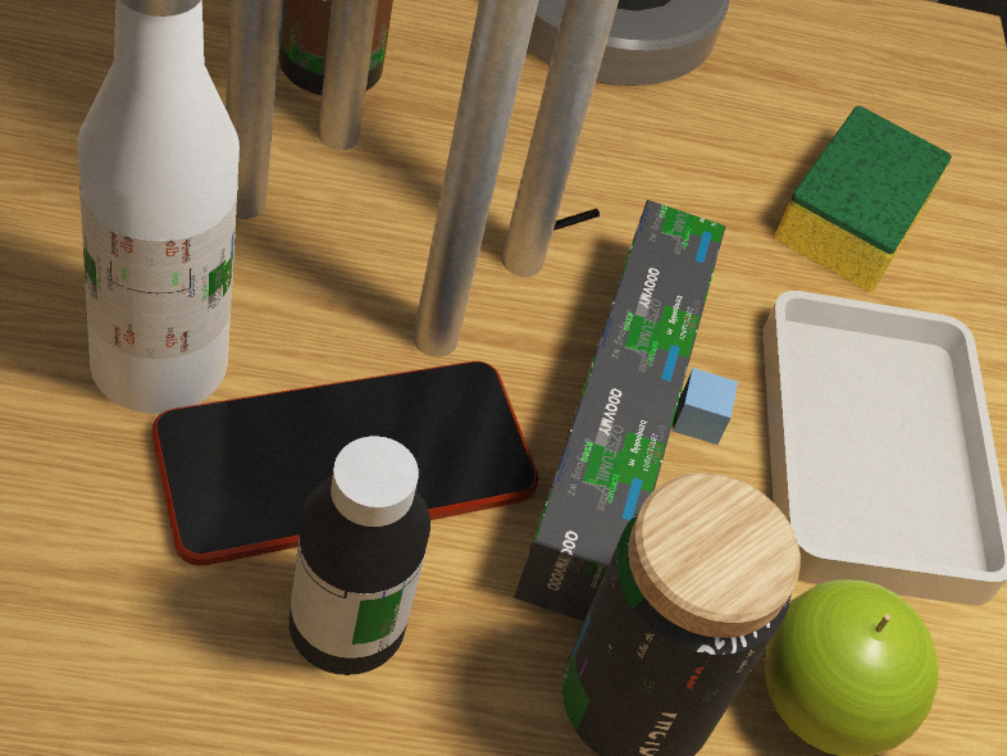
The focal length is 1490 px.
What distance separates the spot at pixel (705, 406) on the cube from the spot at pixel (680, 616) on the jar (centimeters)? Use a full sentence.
The straight-line distance between the spot at pixel (705, 406) on the cube and the spot at pixel (680, 616) on the jar is 19.7 centimeters.
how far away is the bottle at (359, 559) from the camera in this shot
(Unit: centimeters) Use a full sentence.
The camera sees the bottle at (359, 559) at a depth of 53.6 centimeters.
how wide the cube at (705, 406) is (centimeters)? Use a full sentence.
The cube at (705, 406) measures 2.5 centimeters across.
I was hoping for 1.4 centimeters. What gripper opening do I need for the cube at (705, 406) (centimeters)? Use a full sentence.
The width across the cube at (705, 406) works out to 2.5 centimeters.
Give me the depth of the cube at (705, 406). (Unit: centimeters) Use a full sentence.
Seen from the camera, the cube at (705, 406) lies at a depth of 69.8 centimeters.
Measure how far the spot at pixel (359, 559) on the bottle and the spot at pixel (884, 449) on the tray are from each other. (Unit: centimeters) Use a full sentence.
The straight-line distance between the spot at pixel (359, 559) on the bottle and the spot at pixel (884, 449) on the tray is 29.8 centimeters.
